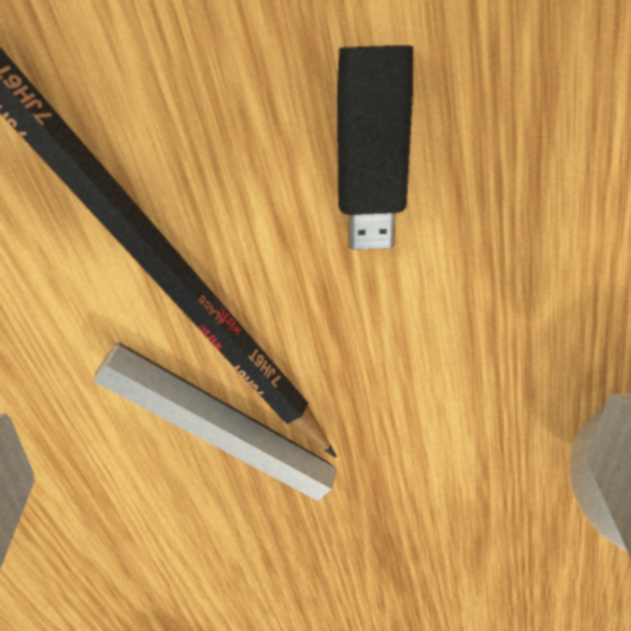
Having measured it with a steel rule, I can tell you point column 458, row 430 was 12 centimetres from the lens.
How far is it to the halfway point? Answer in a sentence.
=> It works out to 6 centimetres.
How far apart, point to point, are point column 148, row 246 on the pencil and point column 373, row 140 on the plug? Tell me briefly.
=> Straight line: 4 centimetres.
